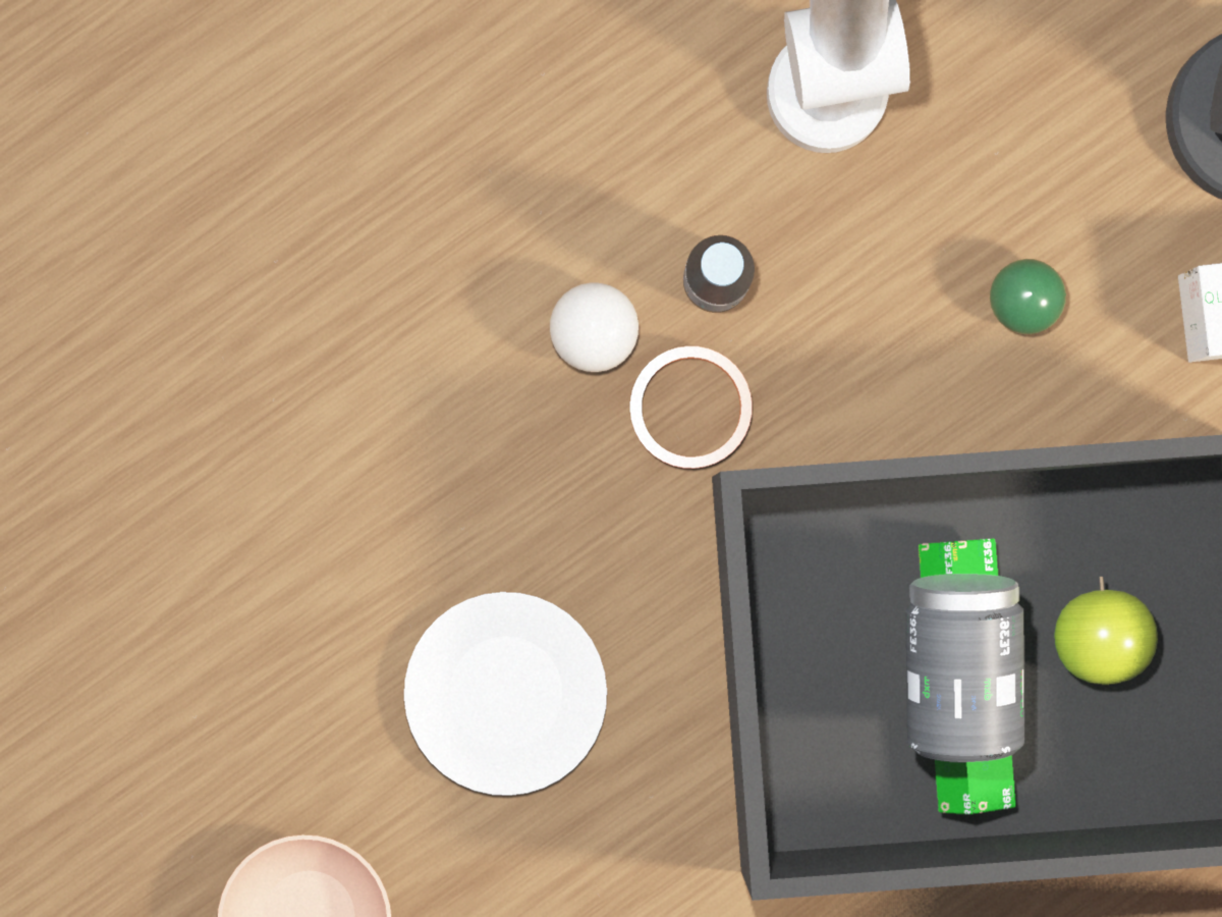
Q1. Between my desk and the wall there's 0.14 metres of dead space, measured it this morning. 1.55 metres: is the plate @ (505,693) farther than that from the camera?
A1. yes

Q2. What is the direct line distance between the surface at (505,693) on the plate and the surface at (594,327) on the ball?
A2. 0.29 metres

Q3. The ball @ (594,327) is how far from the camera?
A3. 2.1 metres

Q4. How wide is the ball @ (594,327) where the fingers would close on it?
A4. 0.07 metres

